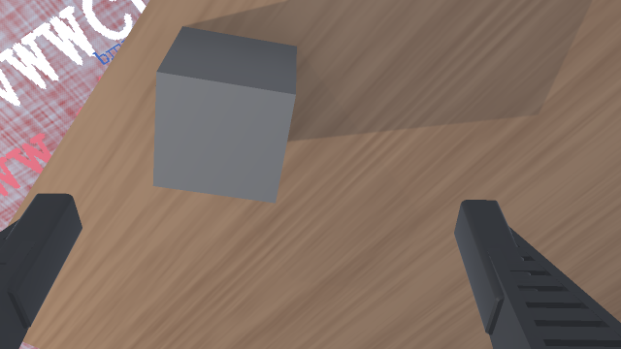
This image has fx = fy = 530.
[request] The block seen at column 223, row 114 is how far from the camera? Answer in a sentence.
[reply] The camera is separated from the block seen at column 223, row 114 by 20cm.
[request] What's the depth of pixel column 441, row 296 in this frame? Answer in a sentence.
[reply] The z-distance from the camera to pixel column 441, row 296 is 33cm.
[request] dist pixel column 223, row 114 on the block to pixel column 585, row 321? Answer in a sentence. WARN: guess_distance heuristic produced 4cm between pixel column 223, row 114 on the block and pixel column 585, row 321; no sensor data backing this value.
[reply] The distance from pixel column 223, row 114 on the block to pixel column 585, row 321 is 14cm.
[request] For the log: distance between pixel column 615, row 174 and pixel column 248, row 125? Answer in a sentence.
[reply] A straight line from pixel column 615, row 174 to pixel column 248, row 125 would be 20cm long.
